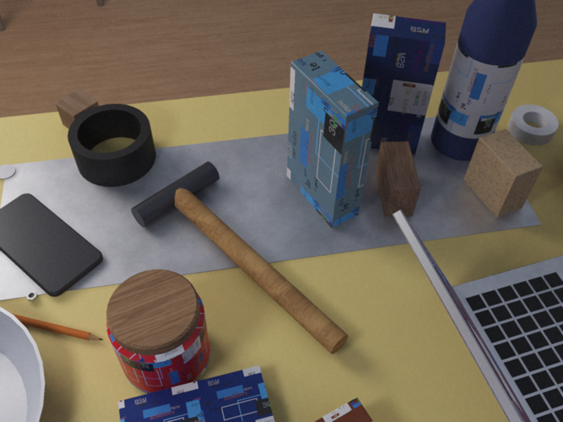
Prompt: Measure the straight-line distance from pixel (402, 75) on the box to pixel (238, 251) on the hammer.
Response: 27.5 cm.

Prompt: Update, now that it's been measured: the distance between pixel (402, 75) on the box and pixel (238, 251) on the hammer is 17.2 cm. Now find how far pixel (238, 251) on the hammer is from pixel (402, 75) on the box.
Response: 17.2 cm.

